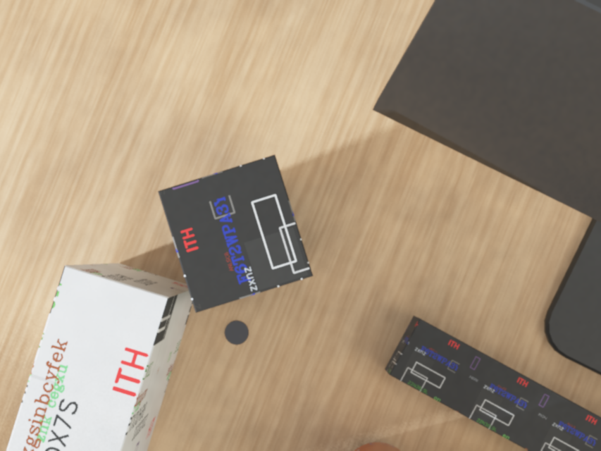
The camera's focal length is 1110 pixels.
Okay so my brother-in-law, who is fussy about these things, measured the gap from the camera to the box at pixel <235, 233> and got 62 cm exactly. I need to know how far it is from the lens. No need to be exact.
62 cm
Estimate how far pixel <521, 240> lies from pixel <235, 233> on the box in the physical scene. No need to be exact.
~28 cm
